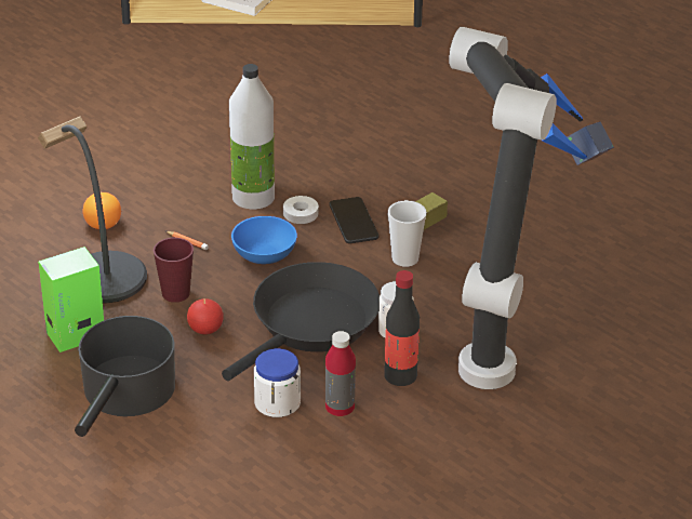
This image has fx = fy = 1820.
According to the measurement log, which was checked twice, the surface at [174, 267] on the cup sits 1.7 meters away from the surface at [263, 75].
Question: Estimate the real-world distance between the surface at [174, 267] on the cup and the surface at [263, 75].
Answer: 1.7 meters.

